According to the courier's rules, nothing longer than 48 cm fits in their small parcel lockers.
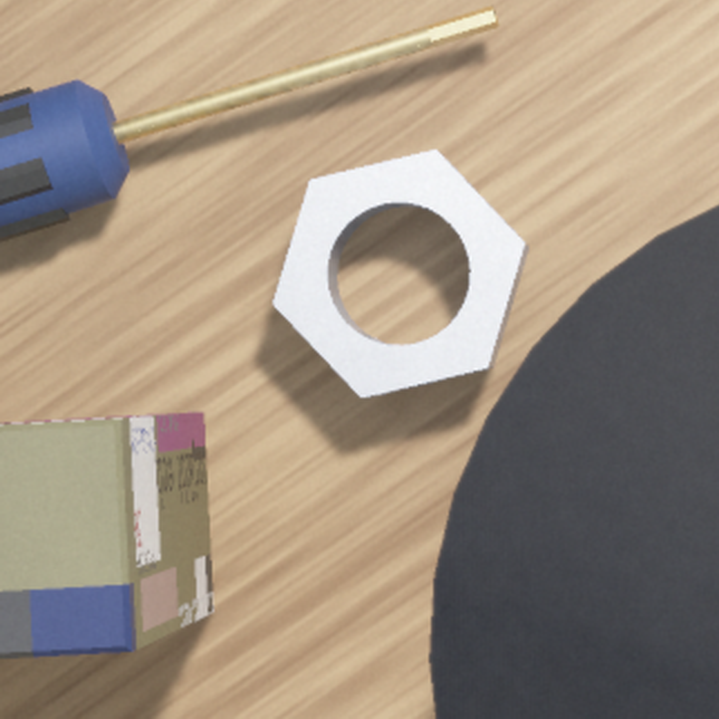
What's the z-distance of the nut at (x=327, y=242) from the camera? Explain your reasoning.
Real span ≈ 3.7 cm
Opposite edges: (276, 303), (525, 244)
Span in the image = √((525 − 276)² + (303 − 244)²) = 256 px
Focal length ≈ 4190 px
Depth = focal length × real span ÷ span in the image = 4190 × 3.7 ÷ 256 = 60.6 cm
